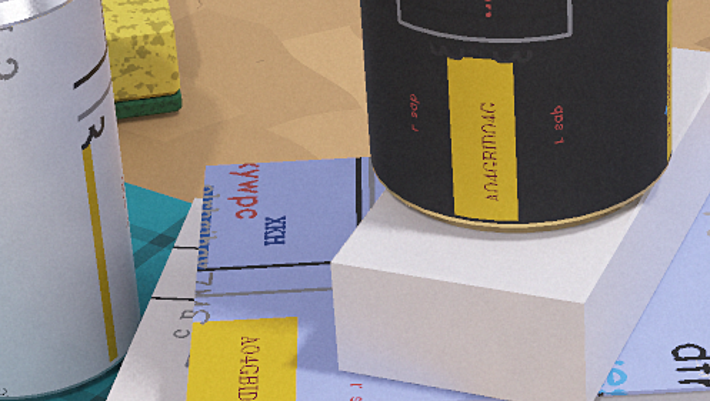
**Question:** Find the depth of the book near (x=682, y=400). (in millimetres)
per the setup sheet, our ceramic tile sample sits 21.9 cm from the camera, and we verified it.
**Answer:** 640

